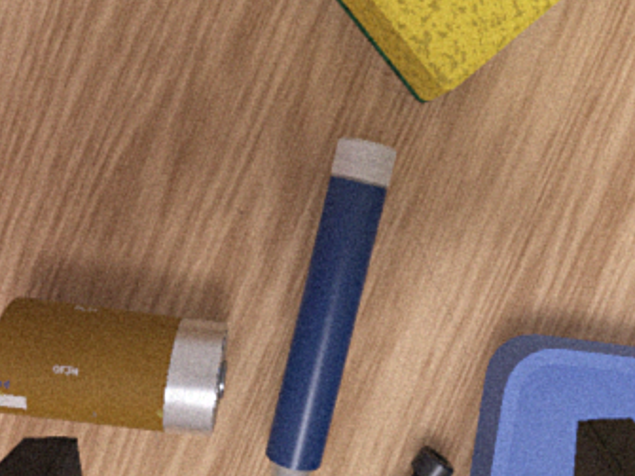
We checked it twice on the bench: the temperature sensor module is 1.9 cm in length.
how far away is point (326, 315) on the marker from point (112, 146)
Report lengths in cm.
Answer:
8.3 cm
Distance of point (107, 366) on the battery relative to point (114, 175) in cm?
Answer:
6 cm
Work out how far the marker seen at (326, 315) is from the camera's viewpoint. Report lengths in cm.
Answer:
20.4 cm
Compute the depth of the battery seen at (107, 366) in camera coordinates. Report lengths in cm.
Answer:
18.8 cm
